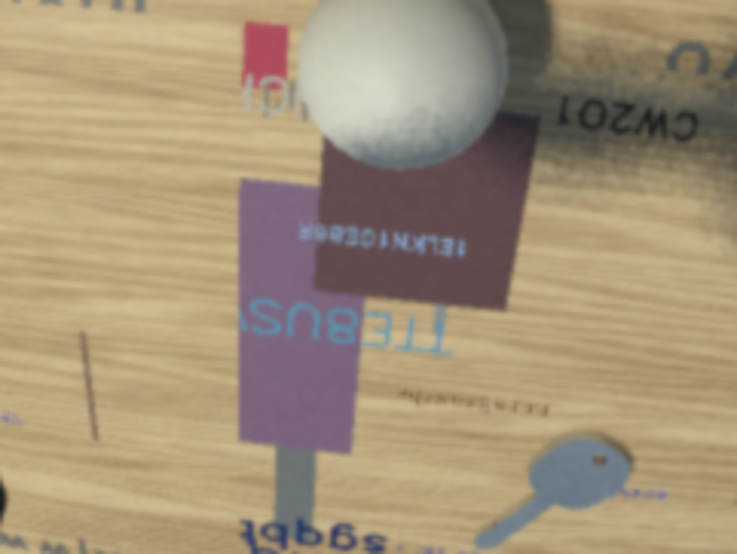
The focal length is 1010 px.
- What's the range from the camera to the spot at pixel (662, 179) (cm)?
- approx. 21.9 cm
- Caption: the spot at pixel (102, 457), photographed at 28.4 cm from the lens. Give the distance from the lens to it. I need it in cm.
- 28.4 cm
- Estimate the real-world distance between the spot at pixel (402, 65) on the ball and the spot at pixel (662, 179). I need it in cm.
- approx. 8 cm
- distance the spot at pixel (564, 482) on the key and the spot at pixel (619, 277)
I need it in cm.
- approx. 6.6 cm
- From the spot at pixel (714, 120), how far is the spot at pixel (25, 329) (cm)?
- approx. 18.1 cm
